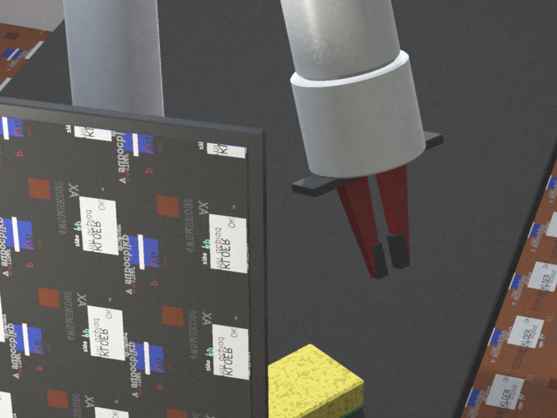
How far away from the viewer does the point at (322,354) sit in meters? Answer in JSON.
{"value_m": 1.63}

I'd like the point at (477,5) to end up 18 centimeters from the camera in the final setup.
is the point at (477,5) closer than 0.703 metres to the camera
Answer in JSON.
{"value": false}

